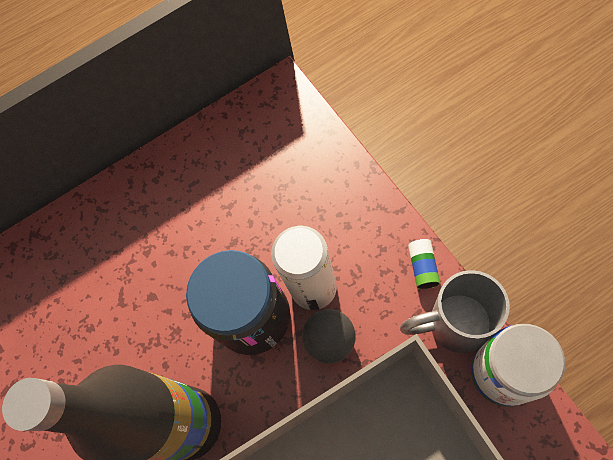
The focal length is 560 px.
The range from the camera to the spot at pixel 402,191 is 1449 millimeters.
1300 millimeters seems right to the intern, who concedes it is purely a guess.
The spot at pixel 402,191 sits 1449 millimeters from the camera.
